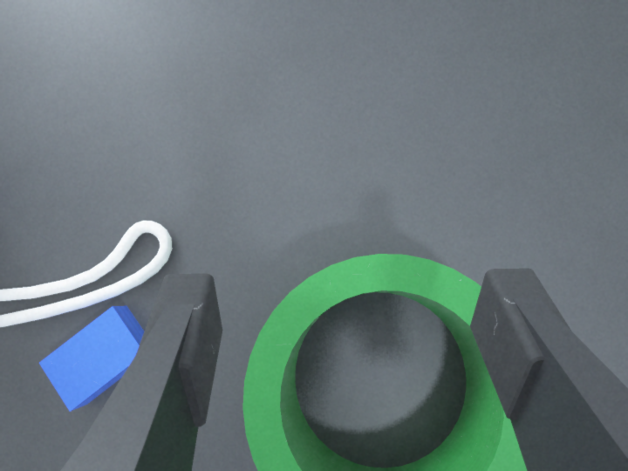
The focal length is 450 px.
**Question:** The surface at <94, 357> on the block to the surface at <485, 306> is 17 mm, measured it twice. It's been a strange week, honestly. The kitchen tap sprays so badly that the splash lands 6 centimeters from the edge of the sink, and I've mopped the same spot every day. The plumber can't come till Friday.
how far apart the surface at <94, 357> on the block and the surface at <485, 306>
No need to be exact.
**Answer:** About 17 centimeters, going by the photo. Is 17 mm a typo?

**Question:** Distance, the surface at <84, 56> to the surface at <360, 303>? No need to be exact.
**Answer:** About 19 centimeters apart.

